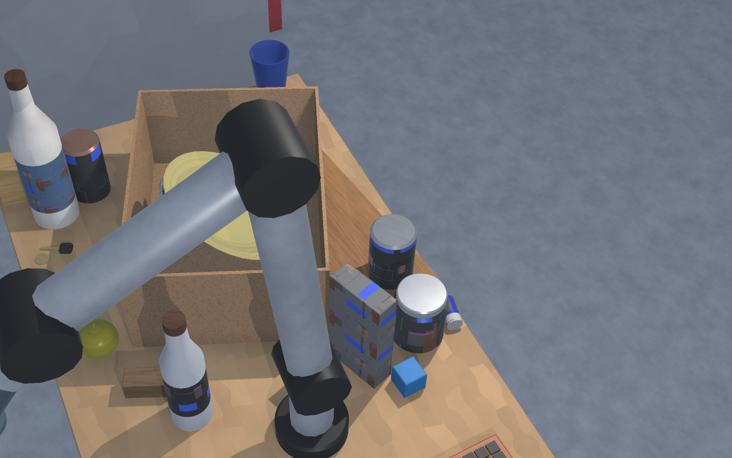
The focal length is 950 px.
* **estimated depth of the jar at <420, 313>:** 4.6 feet.
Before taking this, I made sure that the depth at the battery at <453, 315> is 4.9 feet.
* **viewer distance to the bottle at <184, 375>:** 4.2 feet.
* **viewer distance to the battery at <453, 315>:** 4.9 feet.
